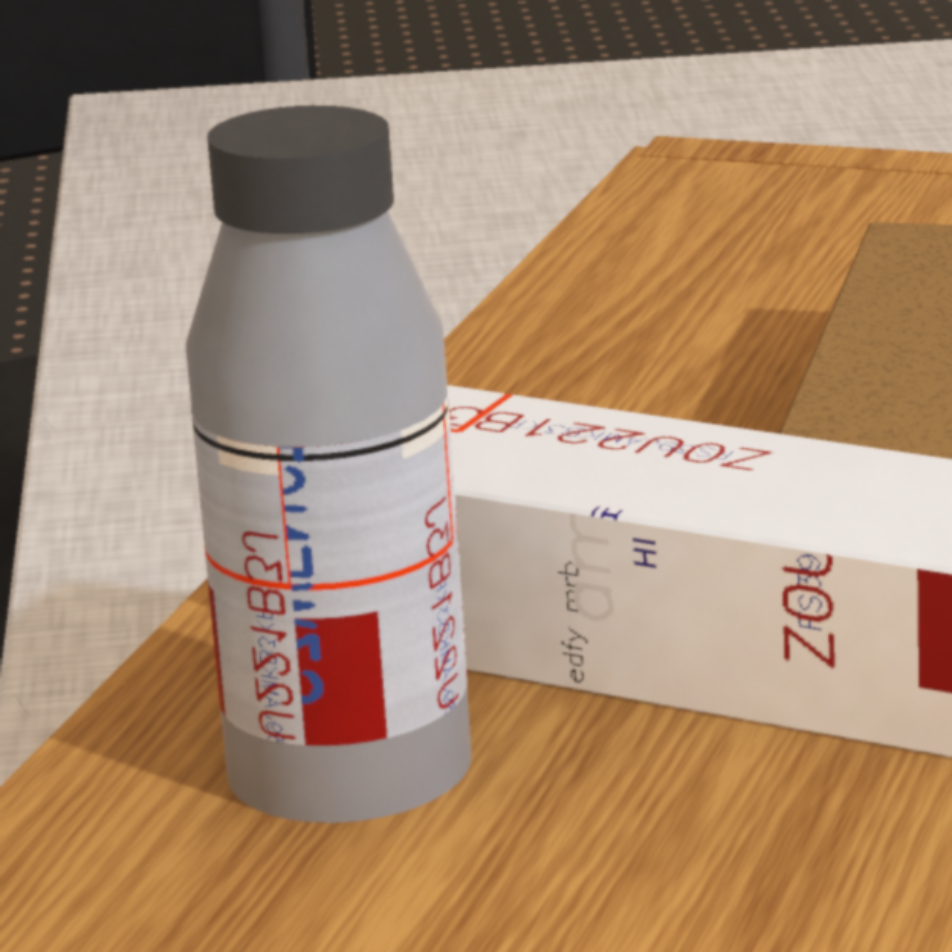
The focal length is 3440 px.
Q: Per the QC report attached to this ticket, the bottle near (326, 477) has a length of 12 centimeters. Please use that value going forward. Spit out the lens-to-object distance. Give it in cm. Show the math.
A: Real size ≈ 12.0 cm (from the question)
Opposite edges: (294, 105), (356, 819)
Size in pixels = √((356 − 294)² + (819 − 105)²) = 717 px
Distance from the camera = focal length × real size ÷ size in pixels = 3440 × 12.0 ÷ 717 = 57.6 cm
